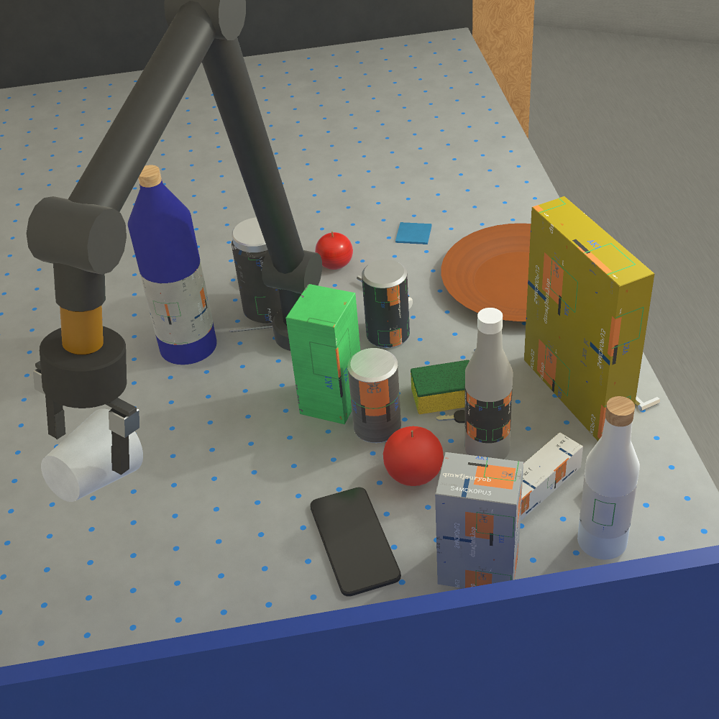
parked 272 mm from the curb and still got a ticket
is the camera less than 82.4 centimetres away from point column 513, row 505 no
